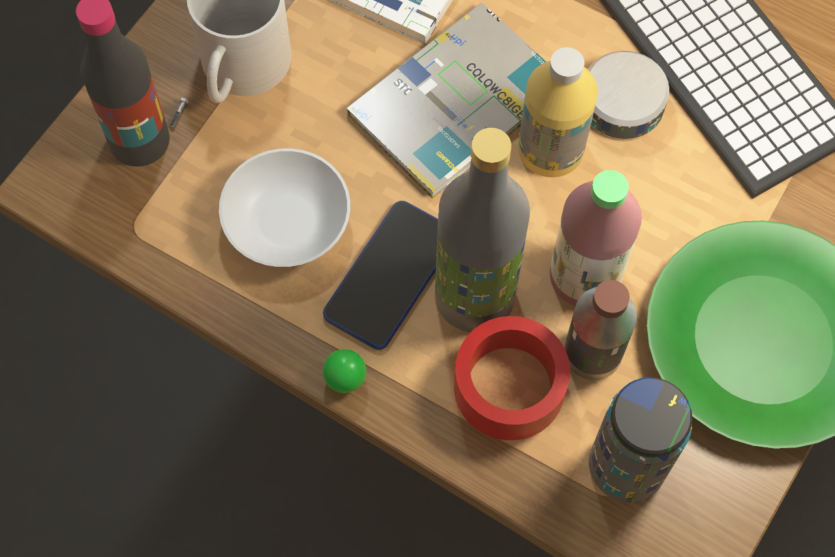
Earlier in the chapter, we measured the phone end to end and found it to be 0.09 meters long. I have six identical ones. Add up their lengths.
0.54 meters
